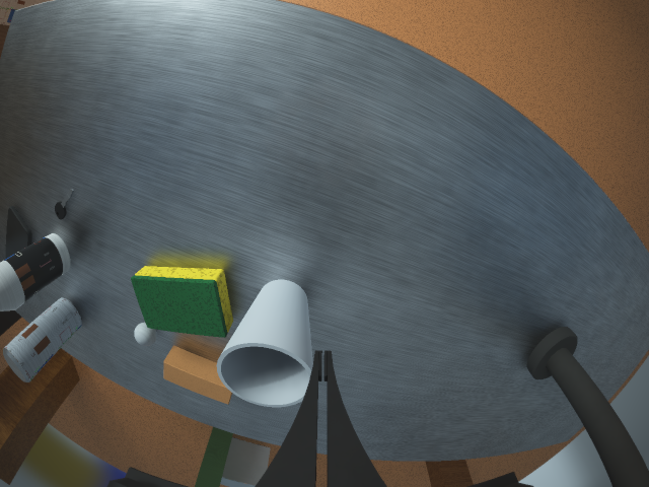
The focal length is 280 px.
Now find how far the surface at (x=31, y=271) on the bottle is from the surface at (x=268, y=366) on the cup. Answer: roughly 11.3 inches
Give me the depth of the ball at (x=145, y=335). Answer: roughly 10.1 inches
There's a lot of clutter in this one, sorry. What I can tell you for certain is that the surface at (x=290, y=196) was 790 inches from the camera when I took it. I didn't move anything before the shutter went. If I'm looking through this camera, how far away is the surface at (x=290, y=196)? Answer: I think there's been a mix-up: it looks like 8.8 inches, not 790 inches.
